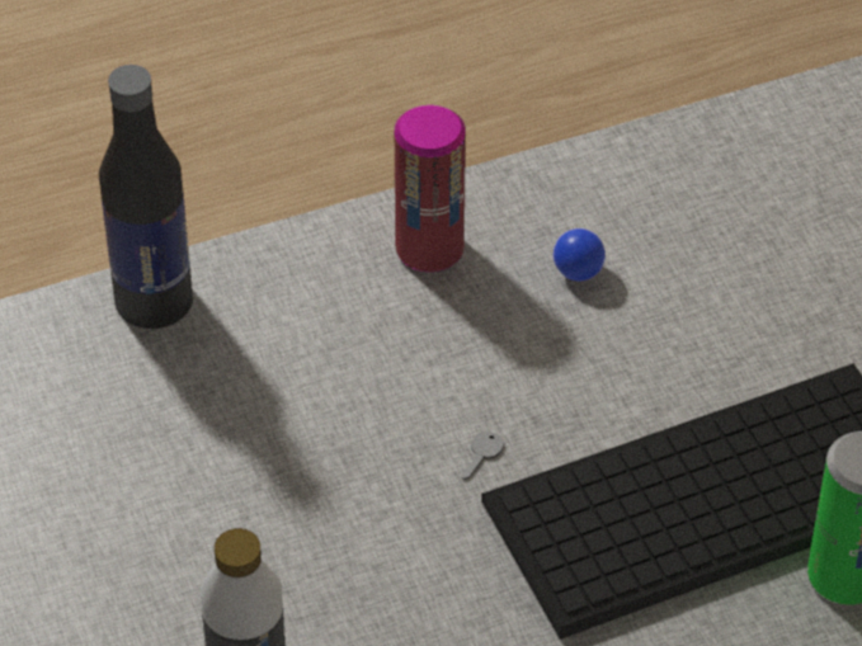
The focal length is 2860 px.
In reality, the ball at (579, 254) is 0.04 meters wide.
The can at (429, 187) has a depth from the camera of 2.1 meters.
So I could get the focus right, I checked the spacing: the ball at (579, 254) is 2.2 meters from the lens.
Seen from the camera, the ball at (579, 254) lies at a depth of 2.2 meters.
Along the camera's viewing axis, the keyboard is 2.07 meters out.
